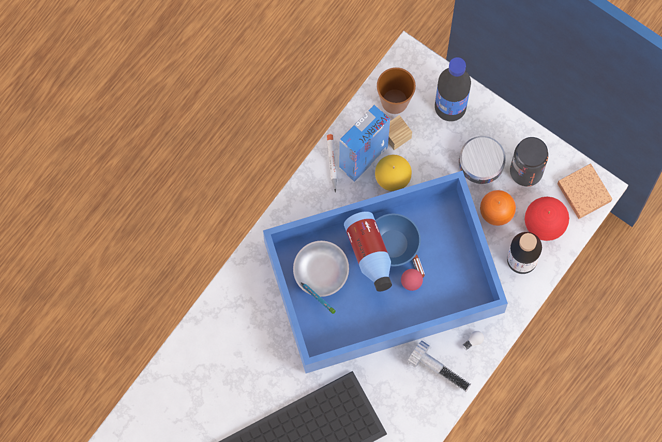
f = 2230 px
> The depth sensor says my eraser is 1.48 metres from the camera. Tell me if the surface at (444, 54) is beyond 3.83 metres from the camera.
Yes.
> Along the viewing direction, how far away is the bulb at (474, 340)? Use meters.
4.03 metres from the camera.
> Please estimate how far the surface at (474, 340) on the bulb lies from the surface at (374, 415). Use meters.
0.23 metres or so.
